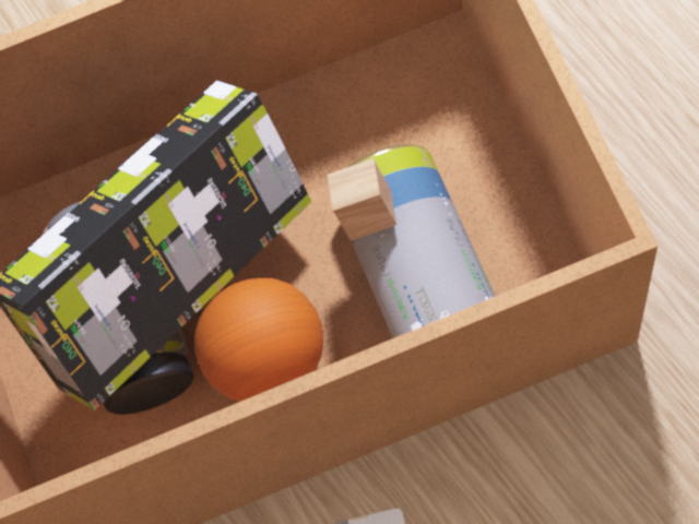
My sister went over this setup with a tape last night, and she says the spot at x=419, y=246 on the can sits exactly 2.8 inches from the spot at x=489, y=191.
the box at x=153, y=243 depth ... 26.5 inches
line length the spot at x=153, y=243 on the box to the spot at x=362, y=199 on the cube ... 3.5 inches
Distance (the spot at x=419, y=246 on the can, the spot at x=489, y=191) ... 2.8 inches
